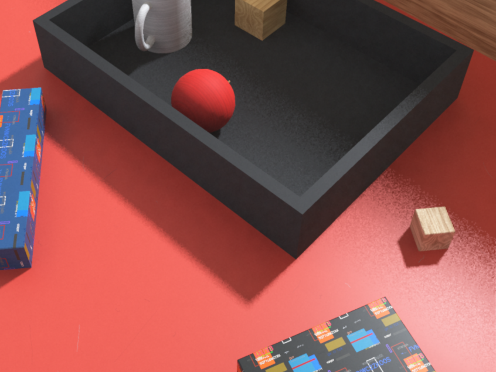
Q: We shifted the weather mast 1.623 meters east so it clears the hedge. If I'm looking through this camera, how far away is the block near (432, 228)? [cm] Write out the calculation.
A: Actual size ≈ 4.0 cm
Endpoints: (411, 230), (453, 226)
Apparent size = √((453 − 411)² + (230 − 226)²) = 42 px
Focal length ≈ 710 px
Depth = focal length × actual size / apparent size = 710 × 4.0 / 42 = 67.6 cm
